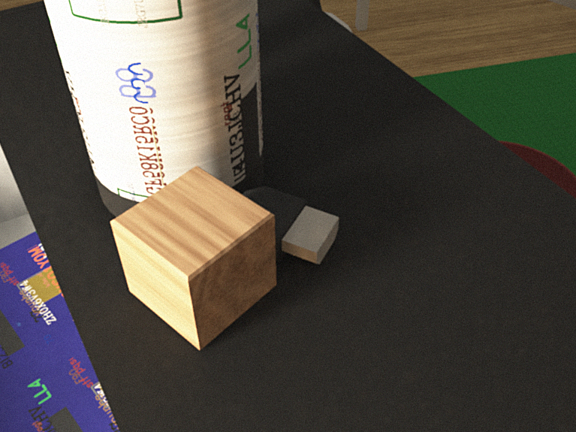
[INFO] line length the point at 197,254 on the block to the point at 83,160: 11.1 centimetres.
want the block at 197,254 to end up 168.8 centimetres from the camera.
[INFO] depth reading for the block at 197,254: 18.2 centimetres.
